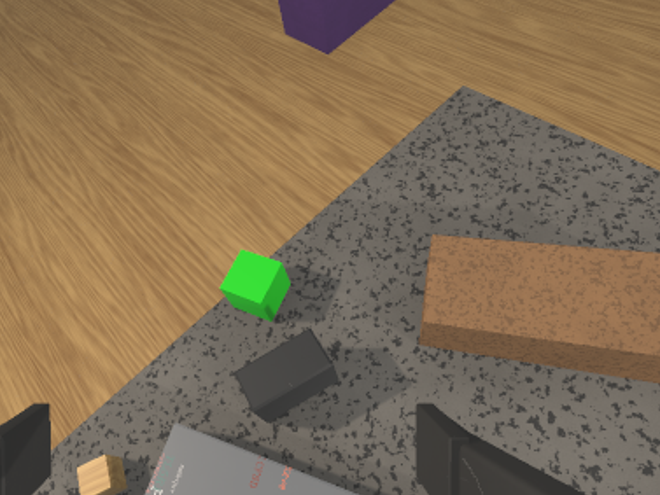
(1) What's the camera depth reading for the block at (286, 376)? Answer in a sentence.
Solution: The block at (286, 376) has a depth from the camera of 21.4 cm.
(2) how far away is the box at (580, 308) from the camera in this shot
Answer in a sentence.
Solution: Along the camera's viewing axis, the box at (580, 308) is 21.7 cm out.
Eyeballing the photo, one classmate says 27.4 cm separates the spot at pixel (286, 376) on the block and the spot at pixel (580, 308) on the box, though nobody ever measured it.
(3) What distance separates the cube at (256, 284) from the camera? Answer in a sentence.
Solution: Seen from the camera, the cube at (256, 284) lies at a depth of 24.9 cm.
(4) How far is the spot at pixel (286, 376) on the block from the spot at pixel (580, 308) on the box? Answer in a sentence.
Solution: The vector from the spot at pixel (286, 376) on the block to the spot at pixel (580, 308) on the box has a length of 13.8 cm.
